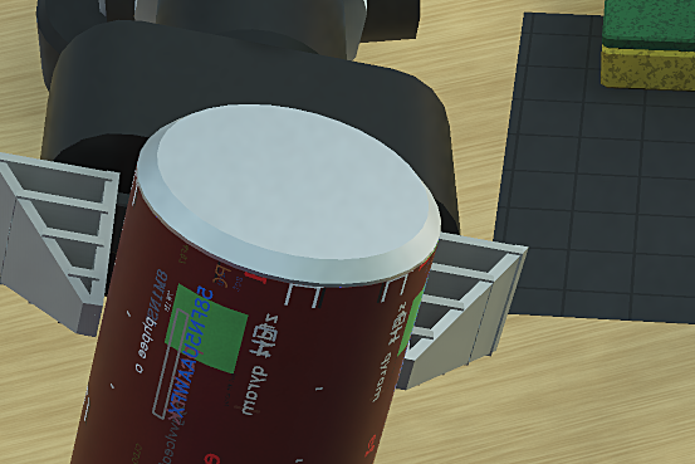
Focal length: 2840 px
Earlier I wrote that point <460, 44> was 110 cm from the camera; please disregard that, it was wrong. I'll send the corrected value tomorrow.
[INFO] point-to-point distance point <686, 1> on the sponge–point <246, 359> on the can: 52.3 cm.
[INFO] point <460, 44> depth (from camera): 116.7 cm.
